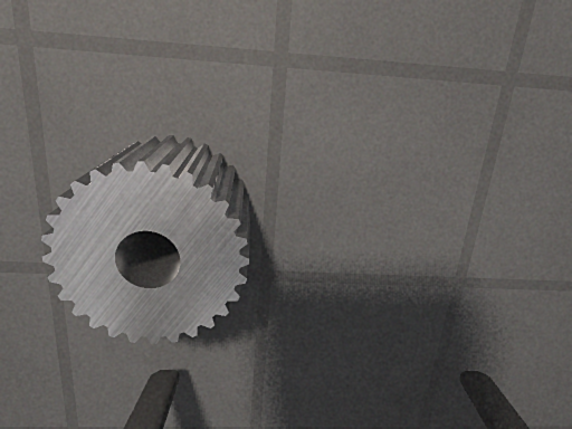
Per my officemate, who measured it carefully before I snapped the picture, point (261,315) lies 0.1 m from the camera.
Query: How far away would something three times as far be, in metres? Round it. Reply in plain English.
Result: It works out to 0.3 m.
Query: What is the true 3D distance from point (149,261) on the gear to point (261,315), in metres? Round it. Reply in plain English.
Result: 0.03 m
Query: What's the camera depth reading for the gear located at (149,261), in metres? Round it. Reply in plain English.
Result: 0.08 m from the camera.
